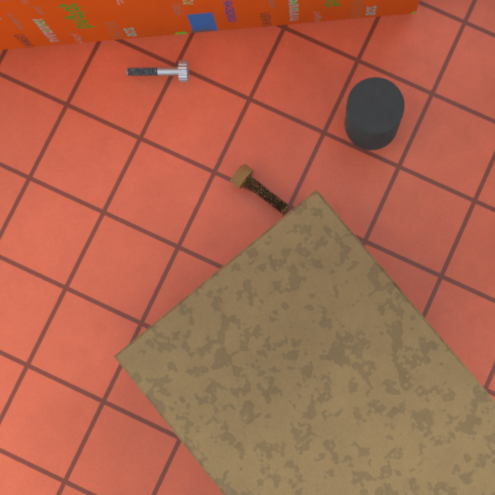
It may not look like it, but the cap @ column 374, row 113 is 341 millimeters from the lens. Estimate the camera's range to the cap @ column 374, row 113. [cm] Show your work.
Distance from the camera = 34.1 cm (given)
There's nothing to calculate: the depth is 34.1 cm.
